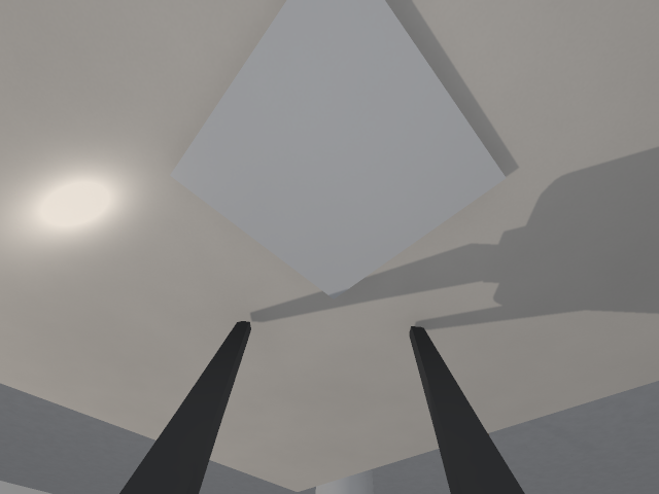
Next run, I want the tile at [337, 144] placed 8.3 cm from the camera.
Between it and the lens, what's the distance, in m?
0.076 m

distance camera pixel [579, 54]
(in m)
0.066 m

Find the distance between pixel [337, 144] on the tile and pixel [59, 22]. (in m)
0.074 m

